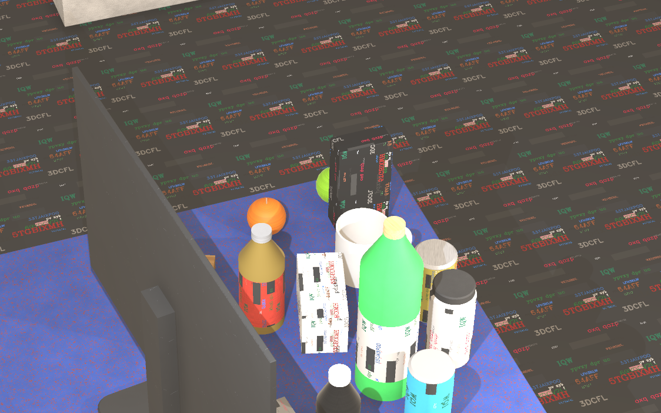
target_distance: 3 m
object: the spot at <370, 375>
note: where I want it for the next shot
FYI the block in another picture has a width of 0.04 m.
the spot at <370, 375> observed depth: 2.5 m
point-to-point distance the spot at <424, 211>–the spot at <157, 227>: 2 m
